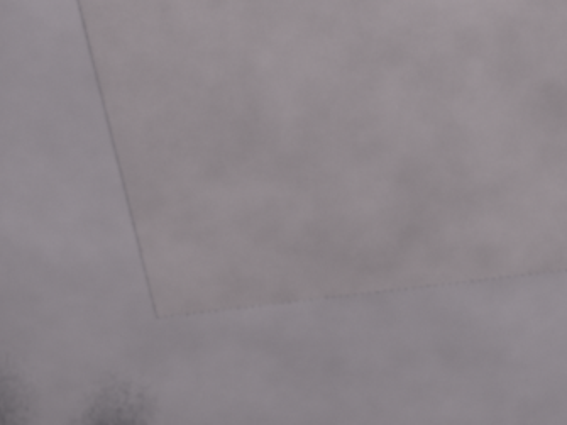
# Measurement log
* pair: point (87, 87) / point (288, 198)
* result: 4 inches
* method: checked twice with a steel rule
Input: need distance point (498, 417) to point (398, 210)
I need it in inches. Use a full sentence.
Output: The Euclidean distance from point (498, 417) to point (398, 210) measures 6 inches.
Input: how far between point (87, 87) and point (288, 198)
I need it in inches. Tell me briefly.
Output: Straight-line distance, point (87, 87) to point (288, 198): 4 inches.
